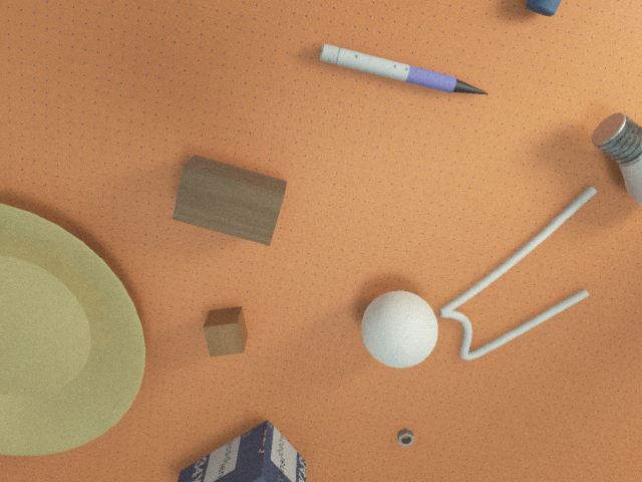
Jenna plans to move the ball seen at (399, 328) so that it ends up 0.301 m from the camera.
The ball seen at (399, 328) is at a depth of 0.359 m.
